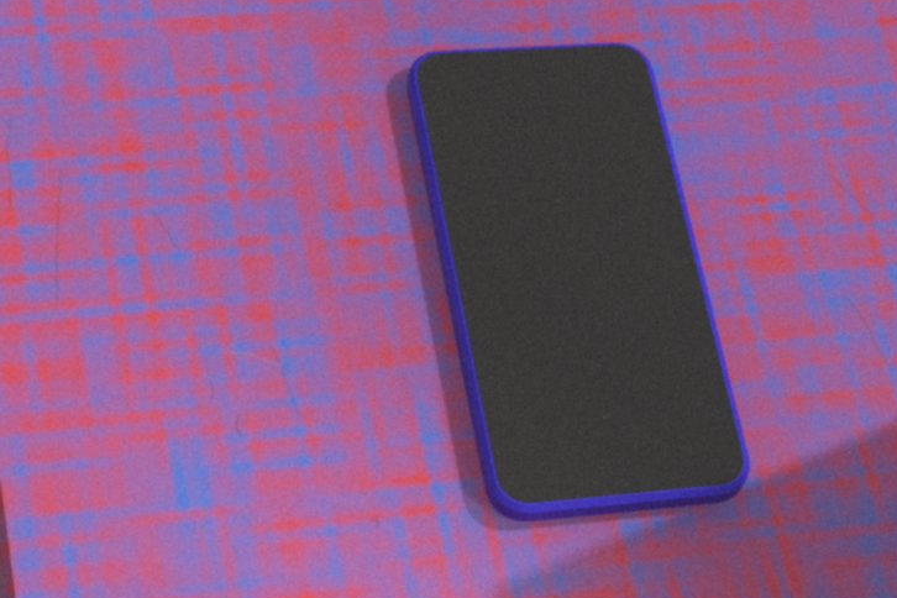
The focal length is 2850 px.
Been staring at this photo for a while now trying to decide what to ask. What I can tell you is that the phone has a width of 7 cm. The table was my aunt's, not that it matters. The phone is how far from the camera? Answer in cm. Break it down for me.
True size = 7.0 cm (your figure)
Endpoints: (449, 302), (697, 253)
Size in the image = sqrt((697 - 449)^2 + (302 - 253)^2) = 253 px
Distance = focal length * true size / size in the image = 2850 * 7.0 / 253 = 78.9 cm
